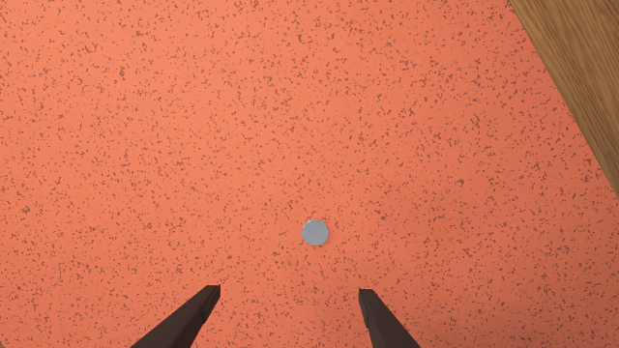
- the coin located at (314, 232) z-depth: 23.5 centimeters
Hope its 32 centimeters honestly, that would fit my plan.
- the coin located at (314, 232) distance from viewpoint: 23.5 centimeters
